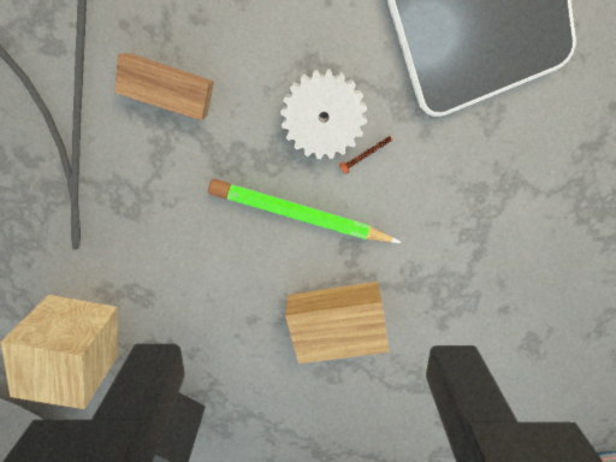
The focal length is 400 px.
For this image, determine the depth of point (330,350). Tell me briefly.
25.1 centimeters or so.
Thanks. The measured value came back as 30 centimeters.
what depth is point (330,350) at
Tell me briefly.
That's given as 30 centimeters.
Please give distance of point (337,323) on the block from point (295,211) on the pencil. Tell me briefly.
It comes to 8.7 centimeters.
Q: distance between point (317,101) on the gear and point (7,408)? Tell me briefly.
I get 37.3 centimeters.
